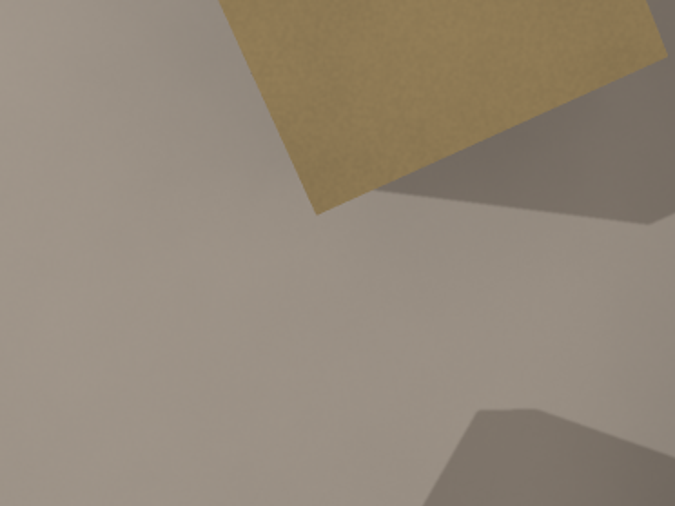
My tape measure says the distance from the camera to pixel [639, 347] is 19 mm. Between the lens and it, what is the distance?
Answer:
19 mm can't be right. It looks like about 19 cm.
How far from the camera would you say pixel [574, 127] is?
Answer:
18.1 cm
